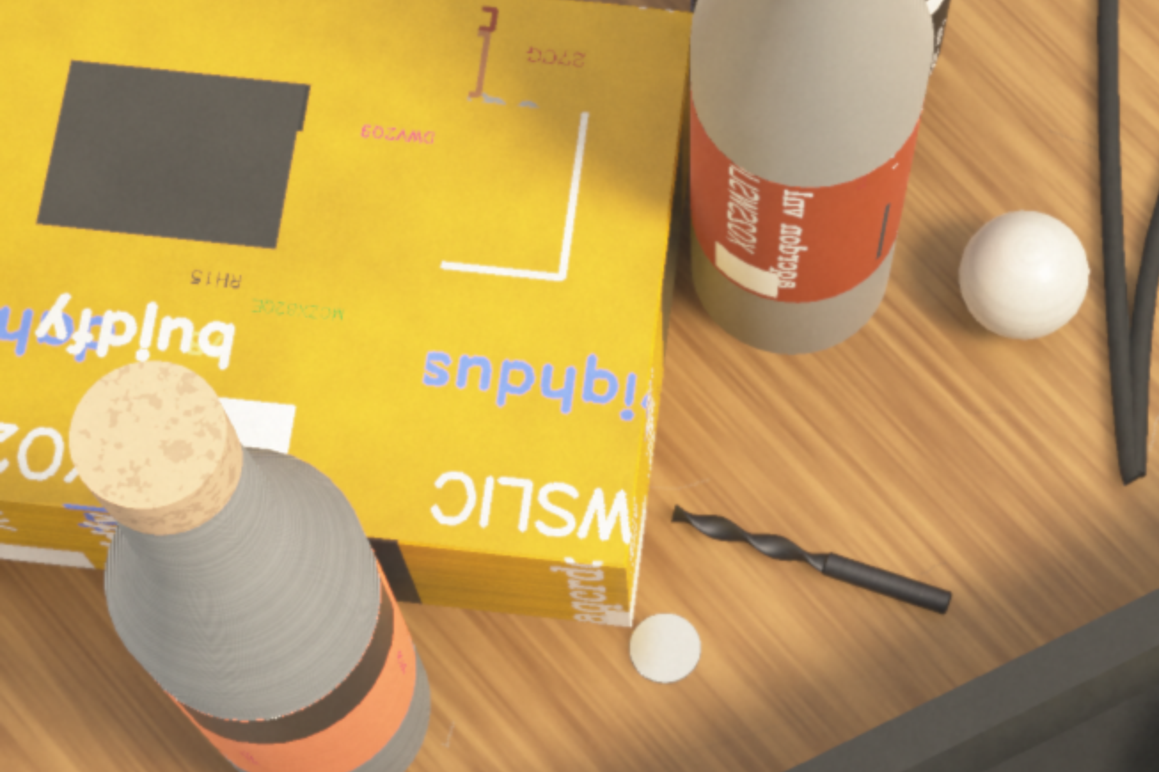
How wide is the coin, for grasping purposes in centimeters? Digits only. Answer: 2
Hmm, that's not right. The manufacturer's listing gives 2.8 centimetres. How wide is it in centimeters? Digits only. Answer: 2.8
